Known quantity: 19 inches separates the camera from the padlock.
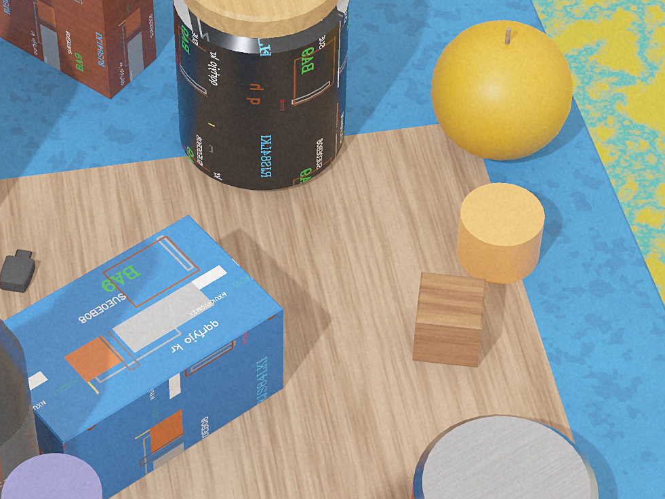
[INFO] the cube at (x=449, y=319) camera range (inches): 41
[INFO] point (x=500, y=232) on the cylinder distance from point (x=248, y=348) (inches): 6.1
